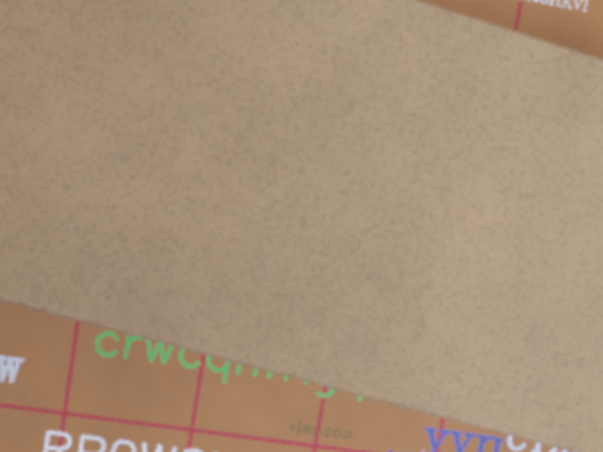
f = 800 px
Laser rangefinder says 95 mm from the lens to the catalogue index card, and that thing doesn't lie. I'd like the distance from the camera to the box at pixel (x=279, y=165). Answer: The depth is 199 mm.
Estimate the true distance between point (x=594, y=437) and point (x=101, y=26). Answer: 166 mm
